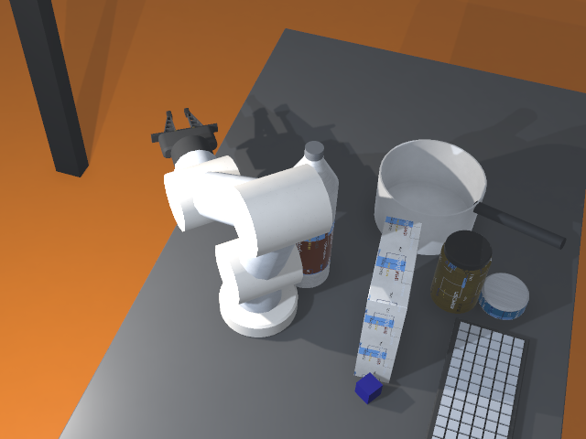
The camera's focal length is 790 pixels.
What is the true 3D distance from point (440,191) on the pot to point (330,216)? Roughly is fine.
The vector from point (440,191) on the pot to point (330,216) has a length of 57 centimeters.

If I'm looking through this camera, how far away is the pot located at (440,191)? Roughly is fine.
The camera is separated from the pot located at (440,191) by 160 centimeters.

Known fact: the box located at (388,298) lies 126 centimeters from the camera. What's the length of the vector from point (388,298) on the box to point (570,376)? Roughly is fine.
Straight-line distance, point (388,298) on the box to point (570,376): 121 centimeters.

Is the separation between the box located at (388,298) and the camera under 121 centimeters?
no

